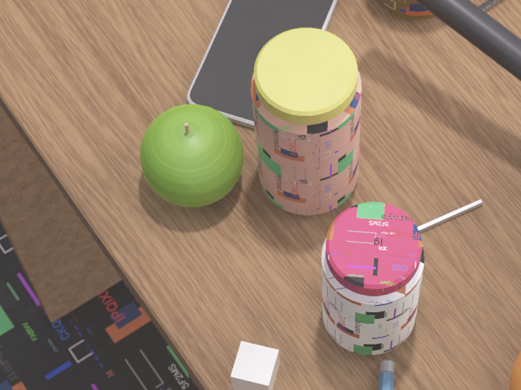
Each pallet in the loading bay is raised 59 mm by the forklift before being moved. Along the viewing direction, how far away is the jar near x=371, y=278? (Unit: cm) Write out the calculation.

Actual size ≈ 6.1 cm
Opposite edges: (321, 278), (421, 278)
Apparent size = 421 - 321 = 100 px
Focal length ≈ 1390 px
Distance = focal length * actual size / apparent size = 1390 * 6.1 / 100 = 84.8 cm
